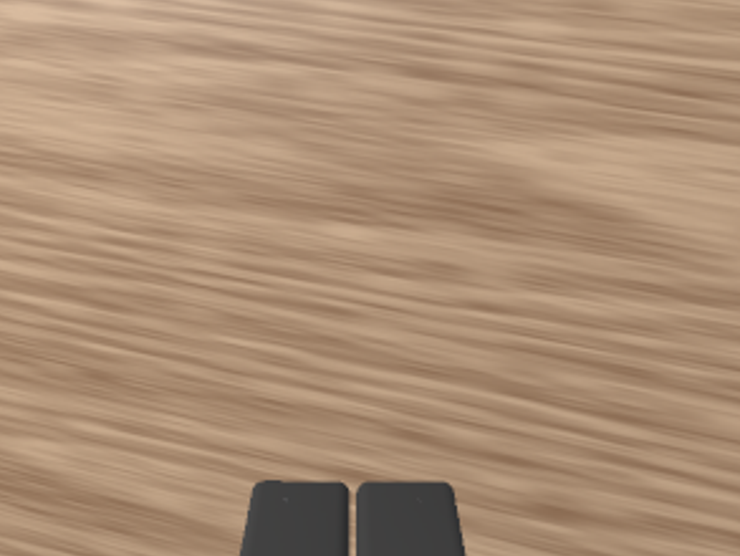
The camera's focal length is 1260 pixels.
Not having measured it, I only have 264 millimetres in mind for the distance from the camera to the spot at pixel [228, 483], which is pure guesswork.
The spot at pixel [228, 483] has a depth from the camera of 158 millimetres.
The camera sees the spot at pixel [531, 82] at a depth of 147 millimetres.
